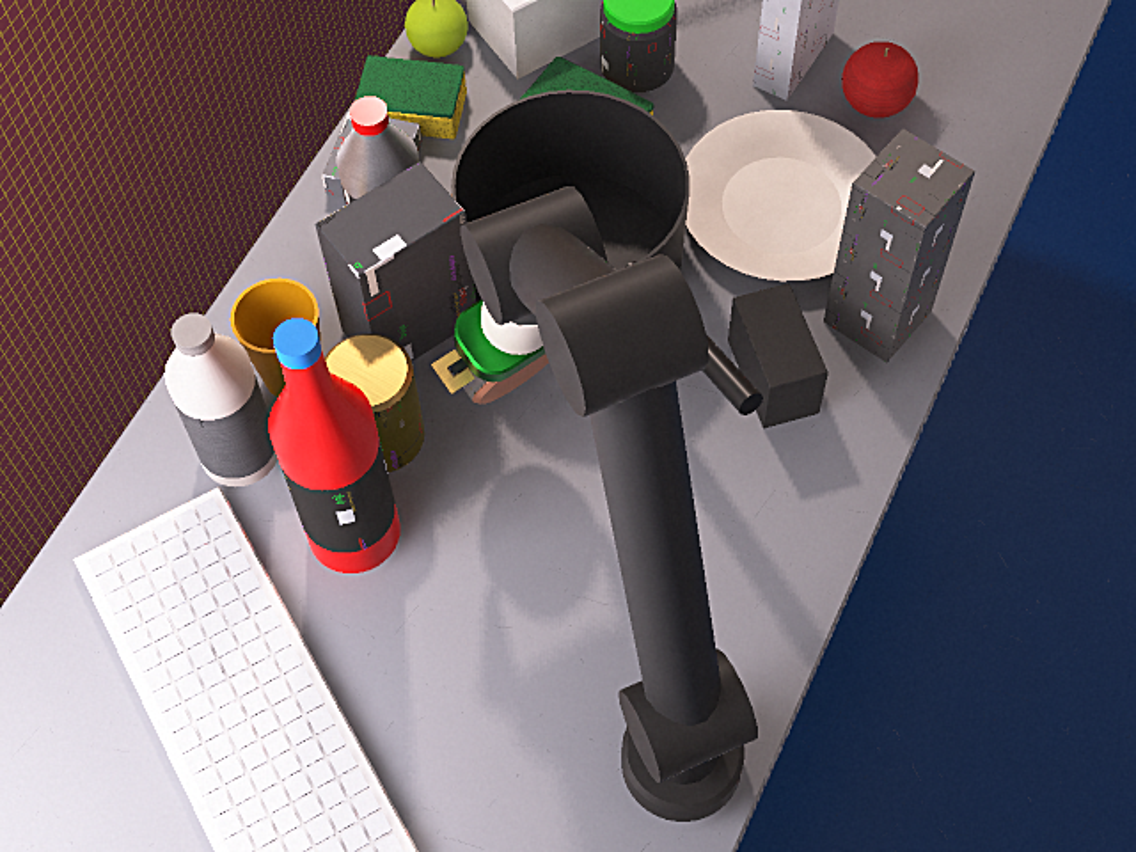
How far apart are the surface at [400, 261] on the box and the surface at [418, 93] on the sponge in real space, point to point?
Approximately 0.29 m.
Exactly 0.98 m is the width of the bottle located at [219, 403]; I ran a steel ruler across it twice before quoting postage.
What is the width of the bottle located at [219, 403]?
That 0.98 m doesn't fit this picture. I'd estimate 0.06 m.
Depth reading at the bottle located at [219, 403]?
Approximately 1.29 m.
